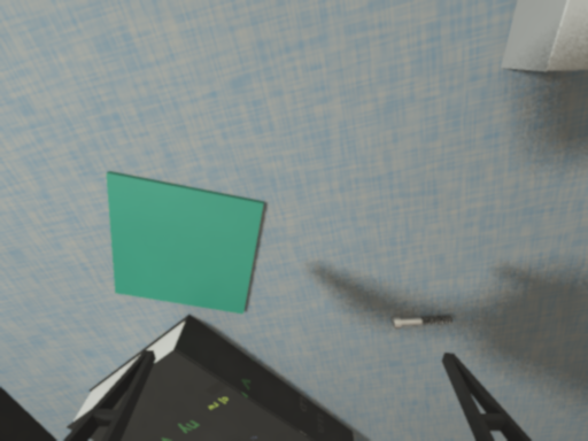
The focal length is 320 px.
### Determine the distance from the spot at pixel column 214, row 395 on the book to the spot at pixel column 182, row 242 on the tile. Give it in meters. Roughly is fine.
About 0.12 m

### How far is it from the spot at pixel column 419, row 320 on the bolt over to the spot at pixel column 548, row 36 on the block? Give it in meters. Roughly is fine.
About 0.18 m

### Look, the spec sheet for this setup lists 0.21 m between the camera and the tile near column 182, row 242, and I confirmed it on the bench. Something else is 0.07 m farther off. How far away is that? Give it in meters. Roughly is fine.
0.28 m

